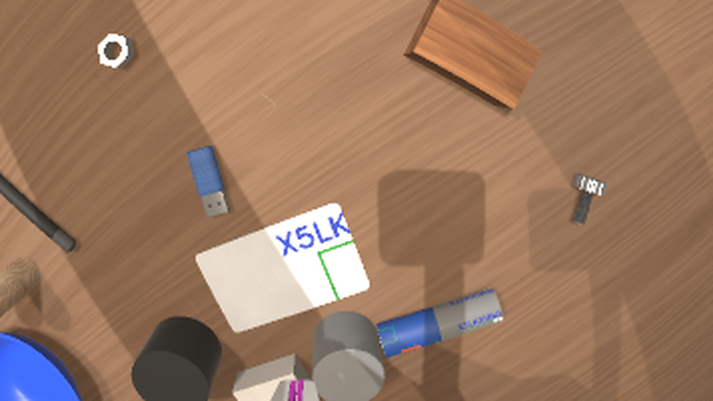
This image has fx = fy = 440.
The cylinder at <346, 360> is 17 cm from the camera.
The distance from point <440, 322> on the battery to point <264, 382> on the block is 8.5 cm.
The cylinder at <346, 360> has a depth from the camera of 17 cm.
